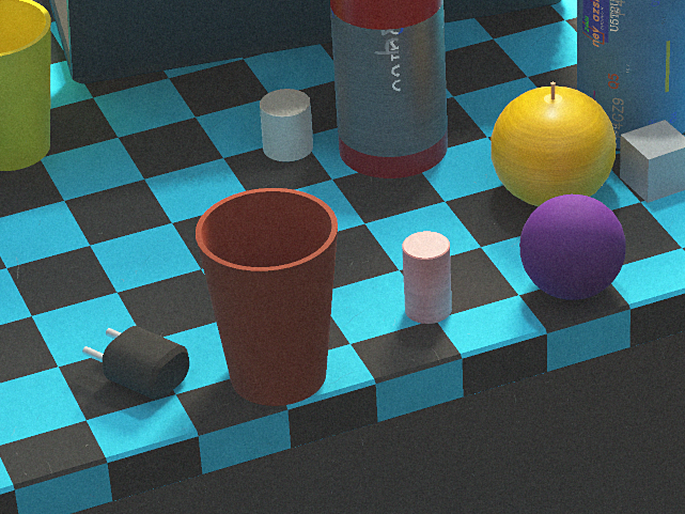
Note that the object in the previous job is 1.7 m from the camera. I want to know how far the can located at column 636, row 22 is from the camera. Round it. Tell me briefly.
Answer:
About 1.5 m.
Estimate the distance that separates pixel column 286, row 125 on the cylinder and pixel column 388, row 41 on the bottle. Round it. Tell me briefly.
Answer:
It comes to 0.1 m.
